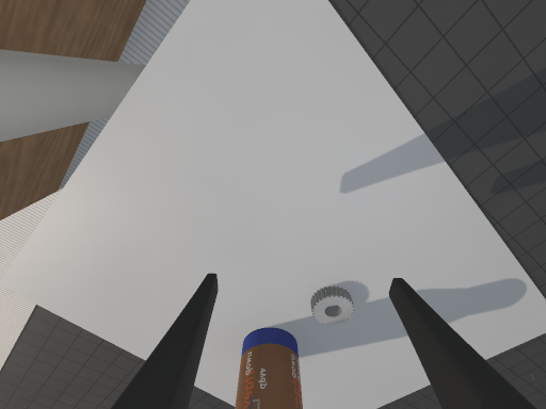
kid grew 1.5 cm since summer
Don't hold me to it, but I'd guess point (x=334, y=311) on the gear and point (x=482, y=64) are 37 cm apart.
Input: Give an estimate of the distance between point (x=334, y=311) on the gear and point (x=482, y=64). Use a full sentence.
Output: Measured point to point, point (x=334, y=311) on the gear and point (x=482, y=64) are 18.3 cm apart.
